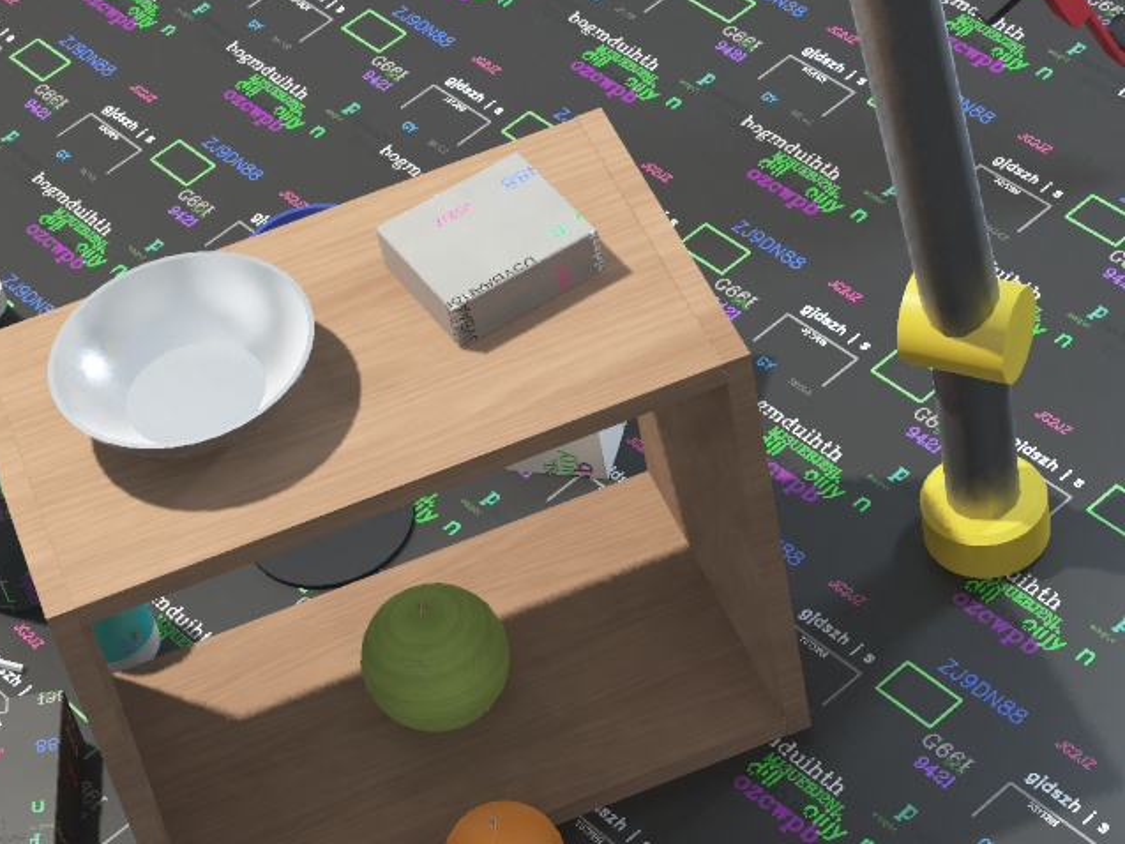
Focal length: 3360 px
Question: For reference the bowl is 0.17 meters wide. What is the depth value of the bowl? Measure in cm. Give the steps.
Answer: True span ≈ 17.0 cm (from the question)
Edge pixels: (50, 354), (308, 354)
Span in the image = 308 − 50 = 258 px
Depth = focal length × true span / span in the image = 3360 × 17.0 / 258 = 221.4 cm
